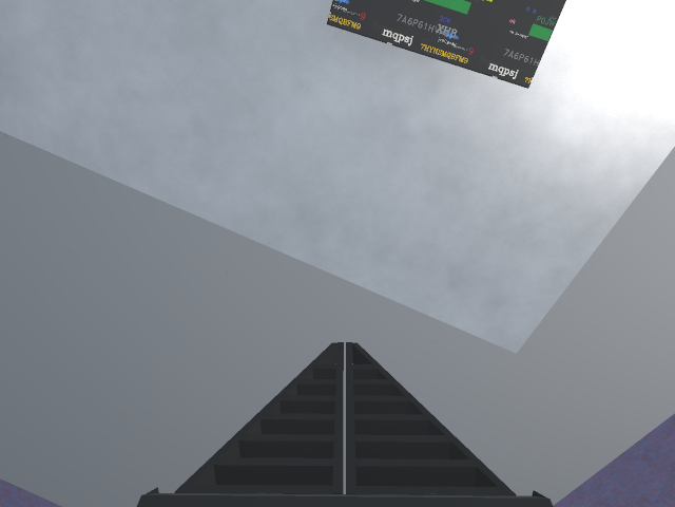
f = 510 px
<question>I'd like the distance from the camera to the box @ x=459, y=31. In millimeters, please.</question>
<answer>I'd estimate 280 mm.</answer>
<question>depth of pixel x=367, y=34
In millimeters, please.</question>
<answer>Roughly 280 mm from the viewpoint.</answer>
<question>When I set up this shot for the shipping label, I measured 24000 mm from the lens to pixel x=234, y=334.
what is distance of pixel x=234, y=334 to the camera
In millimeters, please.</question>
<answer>Roughly 478 mm. The 24000 mm figure must have the wrong number or unit.</answer>
